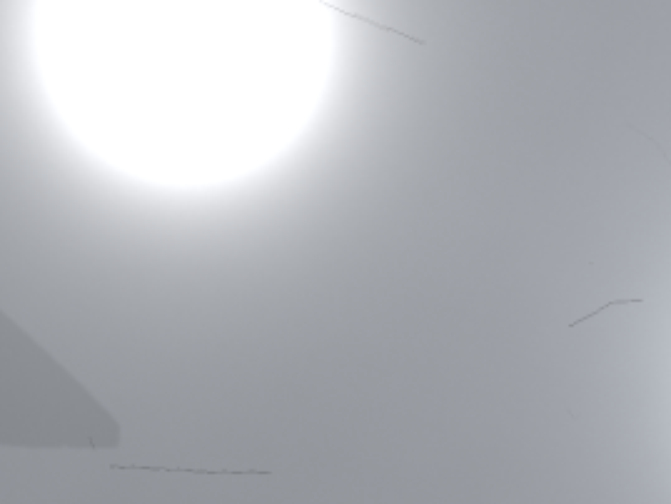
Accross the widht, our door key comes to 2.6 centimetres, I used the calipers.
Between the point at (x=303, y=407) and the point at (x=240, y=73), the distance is 5 centimetres.
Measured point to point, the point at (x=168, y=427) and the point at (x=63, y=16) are 6 centimetres apart.
